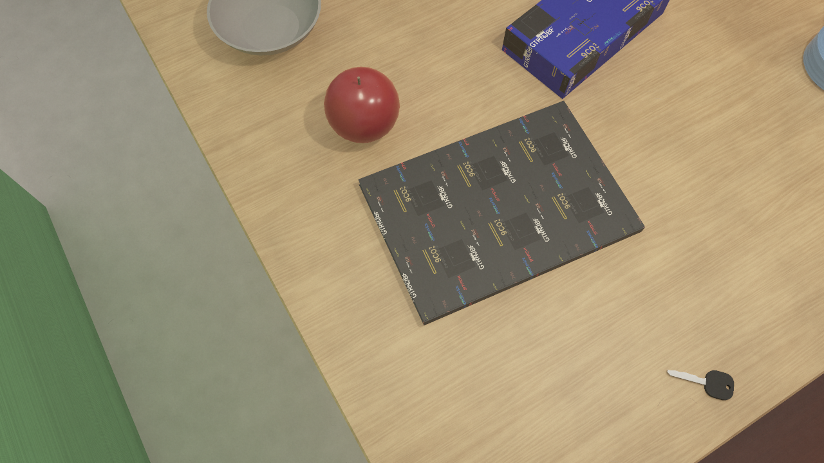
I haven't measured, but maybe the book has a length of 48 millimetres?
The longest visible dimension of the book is 235 millimetres.
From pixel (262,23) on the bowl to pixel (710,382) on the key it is 592 millimetres.
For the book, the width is 162 millimetres.
